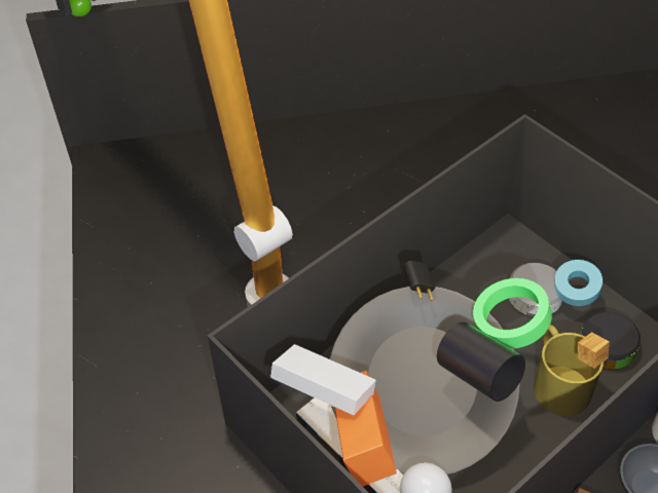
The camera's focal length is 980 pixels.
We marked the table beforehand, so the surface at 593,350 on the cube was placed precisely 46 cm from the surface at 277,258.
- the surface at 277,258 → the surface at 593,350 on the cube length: 46 cm
